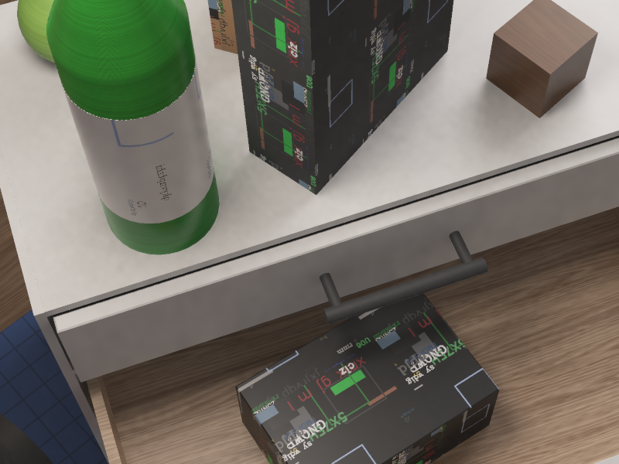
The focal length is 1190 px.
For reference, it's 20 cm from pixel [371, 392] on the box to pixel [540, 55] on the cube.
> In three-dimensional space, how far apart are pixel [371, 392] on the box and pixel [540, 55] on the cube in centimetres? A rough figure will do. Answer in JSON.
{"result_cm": 20}
